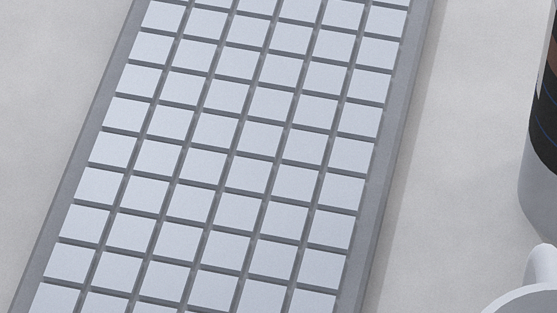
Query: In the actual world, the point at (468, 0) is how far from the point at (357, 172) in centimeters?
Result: 12.5 centimeters
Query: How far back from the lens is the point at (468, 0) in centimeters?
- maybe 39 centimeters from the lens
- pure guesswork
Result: 71.9 centimeters
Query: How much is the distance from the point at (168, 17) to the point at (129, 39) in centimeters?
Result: 2 centimeters
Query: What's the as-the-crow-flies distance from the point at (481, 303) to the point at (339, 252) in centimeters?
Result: 5.9 centimeters
